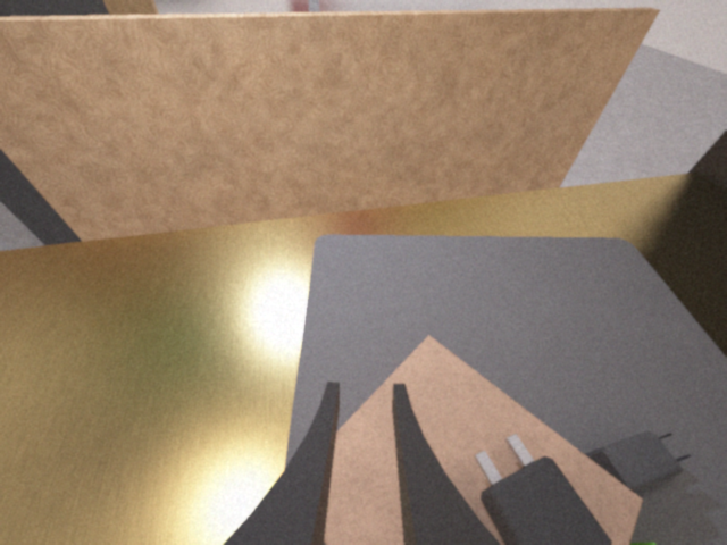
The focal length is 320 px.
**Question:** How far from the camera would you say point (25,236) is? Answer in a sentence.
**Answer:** The distance between the lens and point (25,236) is 58.1 inches.

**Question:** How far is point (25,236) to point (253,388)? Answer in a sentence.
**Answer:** A string stretched from point (25,236) to point (253,388) would measure 77.1 inches.

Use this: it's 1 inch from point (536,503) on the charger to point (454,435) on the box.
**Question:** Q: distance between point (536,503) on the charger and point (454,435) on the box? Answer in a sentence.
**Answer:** In the real scene, point (536,503) on the charger and point (454,435) on the box are separated by 1 inch, point to point.

